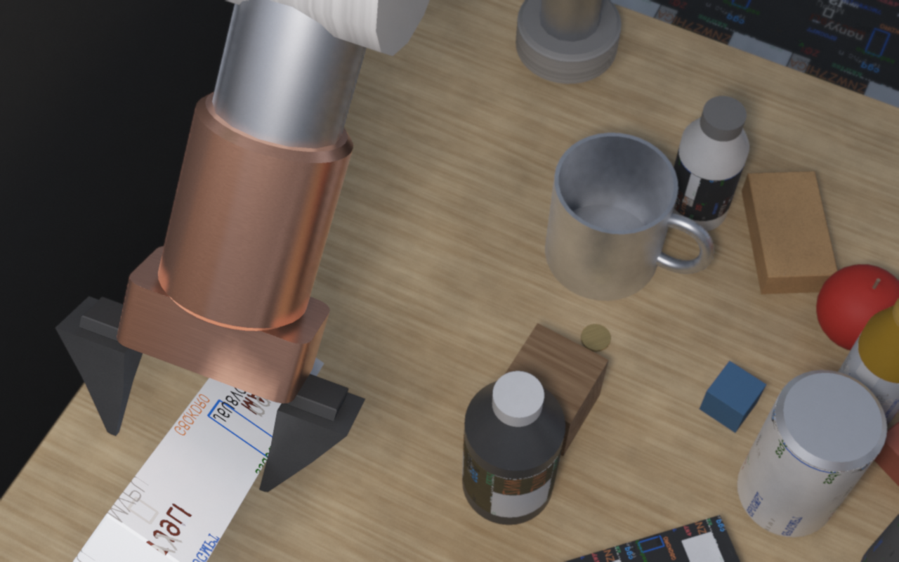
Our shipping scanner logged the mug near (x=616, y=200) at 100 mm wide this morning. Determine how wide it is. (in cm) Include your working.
Physical span = 10.0 cm, as given
No estimate is needed, so the answer is 10.0 cm.
